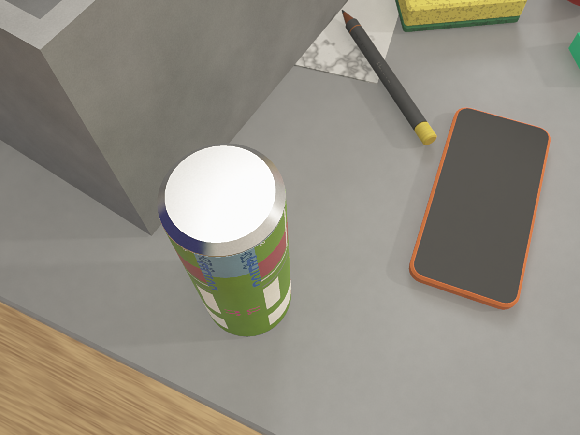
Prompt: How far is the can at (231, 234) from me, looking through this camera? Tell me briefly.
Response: The can at (231, 234) sits 210 mm from the camera.

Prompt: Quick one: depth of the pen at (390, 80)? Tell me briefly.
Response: The pen at (390, 80) is at a depth of 398 mm.

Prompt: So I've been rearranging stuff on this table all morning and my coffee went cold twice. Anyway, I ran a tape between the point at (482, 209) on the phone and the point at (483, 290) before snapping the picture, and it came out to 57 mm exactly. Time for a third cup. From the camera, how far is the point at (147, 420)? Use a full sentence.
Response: Seen from the camera, the point at (147, 420) lies at a depth of 1039 mm.

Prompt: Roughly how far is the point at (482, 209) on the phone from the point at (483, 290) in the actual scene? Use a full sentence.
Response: The straight-line distance between the point at (482, 209) on the phone and the point at (483, 290) is 57 mm.

